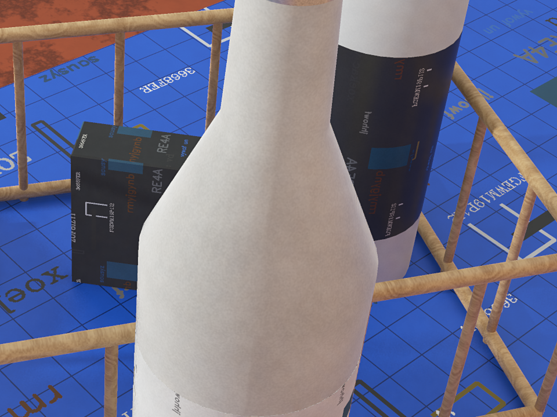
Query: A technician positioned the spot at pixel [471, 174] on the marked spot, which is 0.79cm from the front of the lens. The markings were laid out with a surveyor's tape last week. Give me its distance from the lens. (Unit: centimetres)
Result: Roughly 62.8cm. The 0.79cm figure must have the wrong number or unit.
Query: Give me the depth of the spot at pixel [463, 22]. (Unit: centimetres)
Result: I'd estimate 57.2cm.
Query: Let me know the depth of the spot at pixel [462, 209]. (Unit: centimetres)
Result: 64.3cm from the camera.
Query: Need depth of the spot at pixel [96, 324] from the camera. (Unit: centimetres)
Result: Estimated at 61.9cm.
